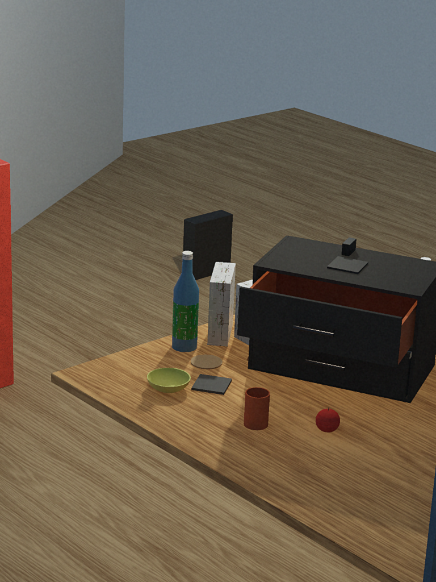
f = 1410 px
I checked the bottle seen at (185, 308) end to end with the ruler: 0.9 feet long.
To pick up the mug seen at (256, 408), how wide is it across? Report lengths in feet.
The mug seen at (256, 408) has a width of 0.2 feet.
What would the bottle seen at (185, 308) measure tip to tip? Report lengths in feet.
The true length of the bottle seen at (185, 308), not its pixel size, is 0.9 feet.
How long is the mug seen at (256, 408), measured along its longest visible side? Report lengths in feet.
The overall length of the mug seen at (256, 408) works out to 0.3 feet.
